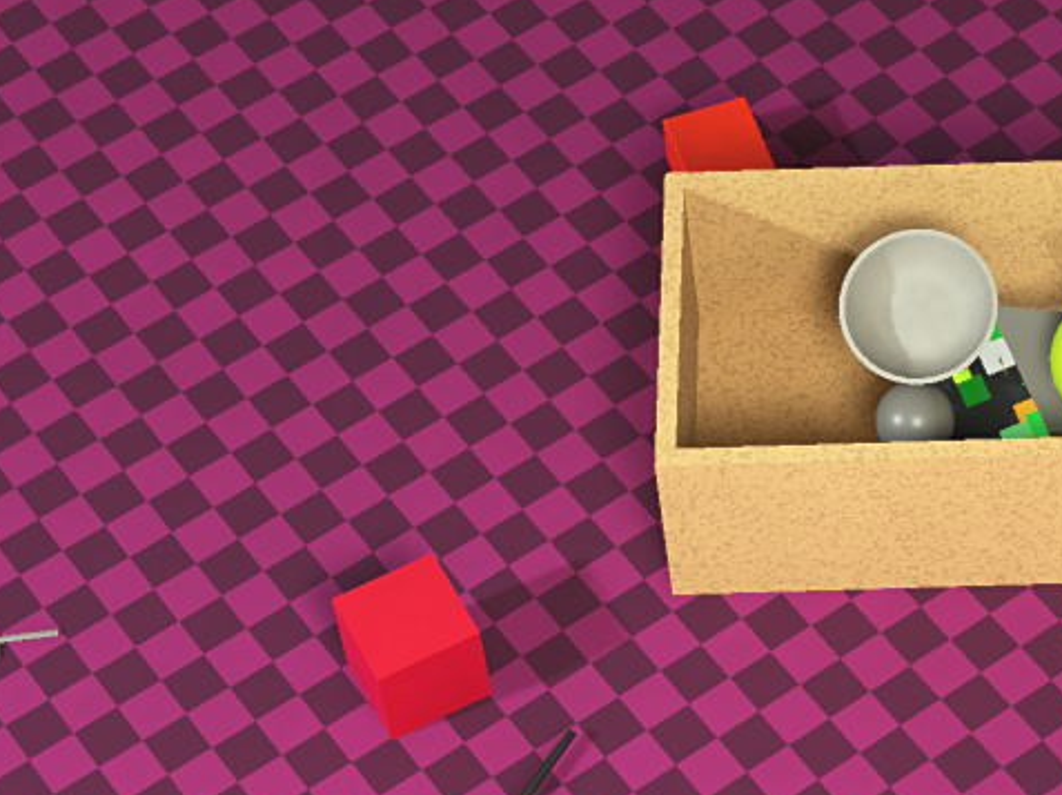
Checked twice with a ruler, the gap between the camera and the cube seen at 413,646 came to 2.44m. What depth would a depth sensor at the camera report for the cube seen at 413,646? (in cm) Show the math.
Distance ≈ 244.0 cm (from the question)
So the depth is 244.0 cm.
